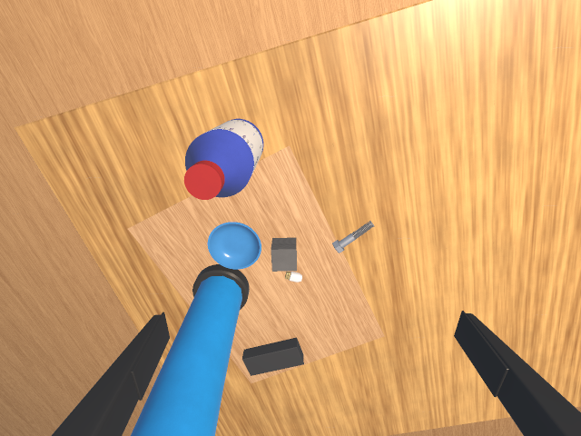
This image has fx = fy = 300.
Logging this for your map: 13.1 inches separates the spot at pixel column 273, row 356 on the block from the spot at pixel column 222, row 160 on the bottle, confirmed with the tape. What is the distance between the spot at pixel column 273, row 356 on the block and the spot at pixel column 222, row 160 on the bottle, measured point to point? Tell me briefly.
13.1 inches
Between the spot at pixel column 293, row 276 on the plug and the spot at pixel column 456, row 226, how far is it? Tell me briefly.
8.5 inches
